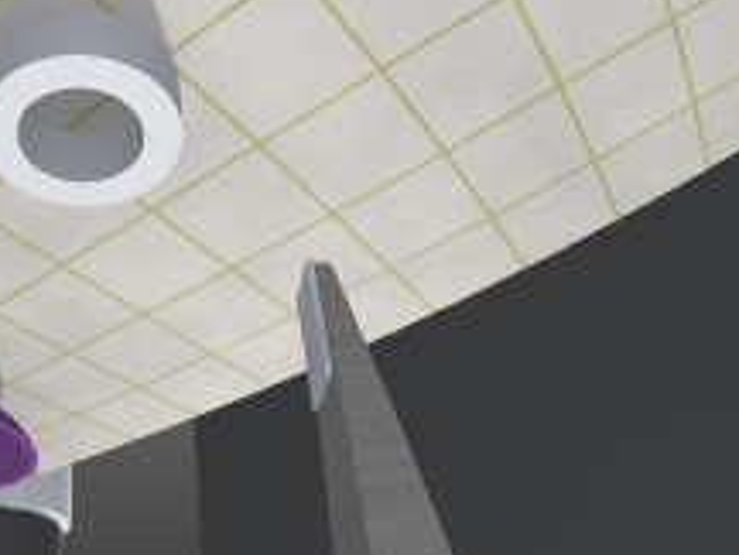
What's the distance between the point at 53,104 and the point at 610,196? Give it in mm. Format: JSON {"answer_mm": 197}
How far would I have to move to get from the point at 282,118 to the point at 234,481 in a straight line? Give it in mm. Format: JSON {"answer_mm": 614}
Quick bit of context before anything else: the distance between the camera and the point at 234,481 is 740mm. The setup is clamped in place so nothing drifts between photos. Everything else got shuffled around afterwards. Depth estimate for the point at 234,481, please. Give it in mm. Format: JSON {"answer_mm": 740}
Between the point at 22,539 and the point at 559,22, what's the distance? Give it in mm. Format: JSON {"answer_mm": 360}
